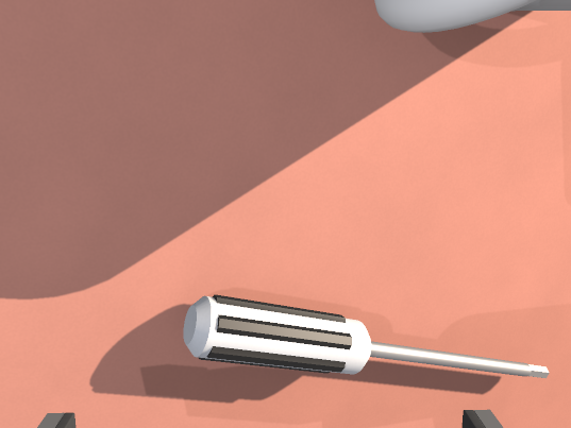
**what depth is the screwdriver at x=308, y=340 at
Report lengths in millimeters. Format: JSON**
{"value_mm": 153}

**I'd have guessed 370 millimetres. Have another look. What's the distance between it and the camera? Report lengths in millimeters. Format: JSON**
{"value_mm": 153}

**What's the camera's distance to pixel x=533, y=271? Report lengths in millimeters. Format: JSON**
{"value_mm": 200}

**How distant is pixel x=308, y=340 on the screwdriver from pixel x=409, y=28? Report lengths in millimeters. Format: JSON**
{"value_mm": 89}

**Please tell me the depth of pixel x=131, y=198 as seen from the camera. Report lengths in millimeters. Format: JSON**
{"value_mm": 139}

